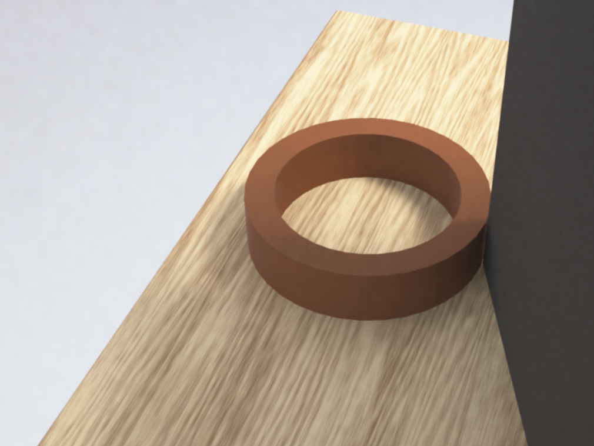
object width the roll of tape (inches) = 3.7
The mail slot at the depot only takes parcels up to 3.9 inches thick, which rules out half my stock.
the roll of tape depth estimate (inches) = 15.6
